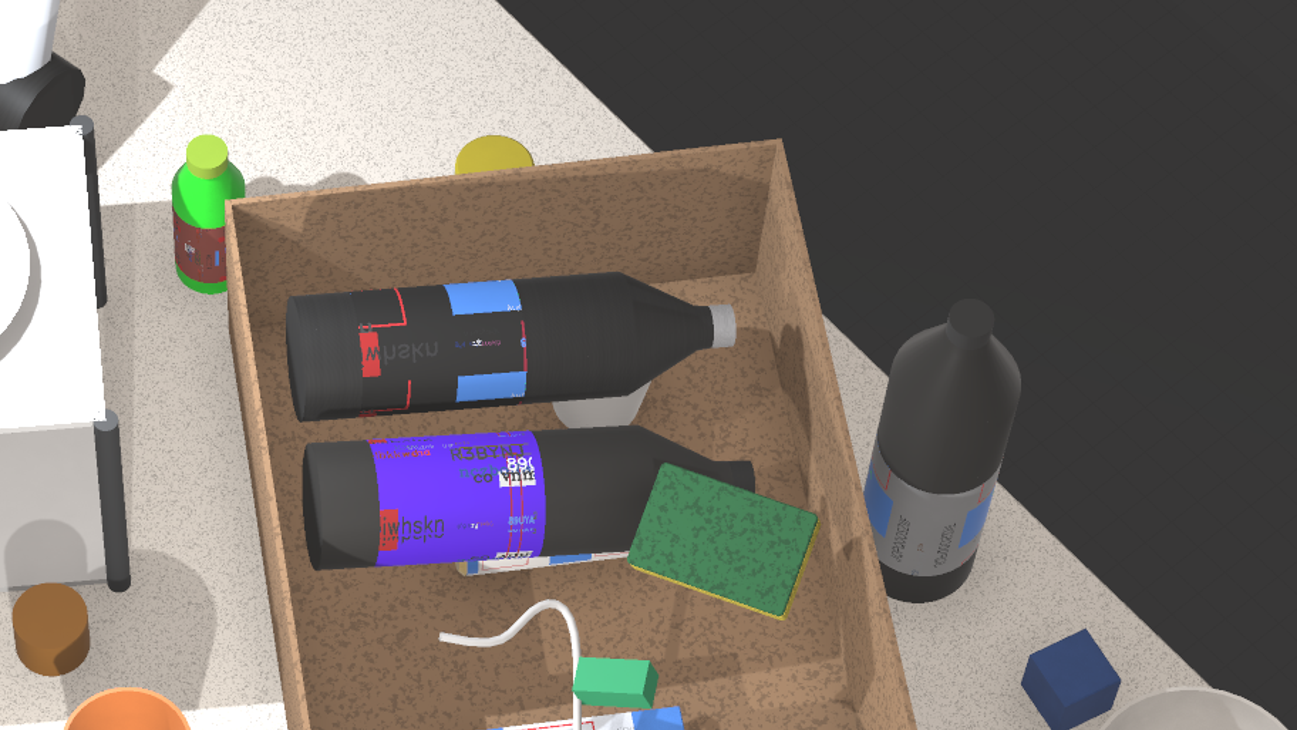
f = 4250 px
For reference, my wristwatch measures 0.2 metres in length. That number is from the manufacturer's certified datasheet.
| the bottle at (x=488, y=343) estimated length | 0.32 metres |
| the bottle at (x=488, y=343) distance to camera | 2.93 metres |
